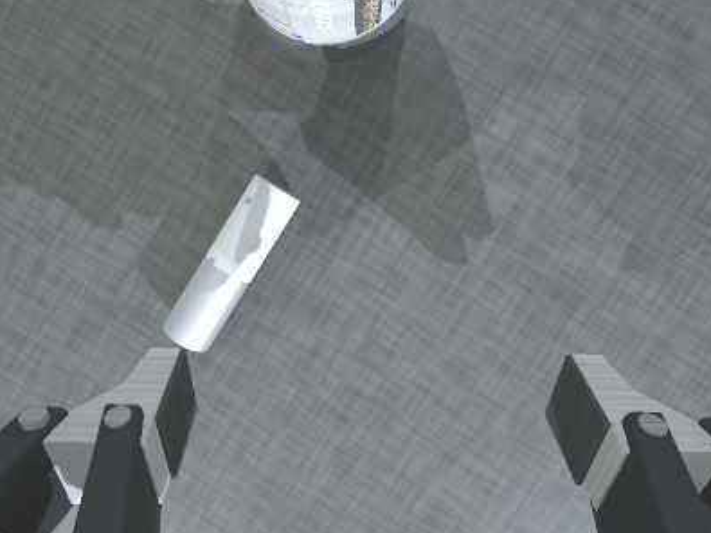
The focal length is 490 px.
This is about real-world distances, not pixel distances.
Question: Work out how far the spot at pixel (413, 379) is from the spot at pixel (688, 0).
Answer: 128 mm

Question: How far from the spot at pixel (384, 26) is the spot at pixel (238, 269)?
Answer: 74 mm

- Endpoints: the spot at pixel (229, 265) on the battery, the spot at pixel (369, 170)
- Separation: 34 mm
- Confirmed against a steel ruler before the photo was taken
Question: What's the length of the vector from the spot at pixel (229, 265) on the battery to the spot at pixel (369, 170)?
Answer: 34 mm

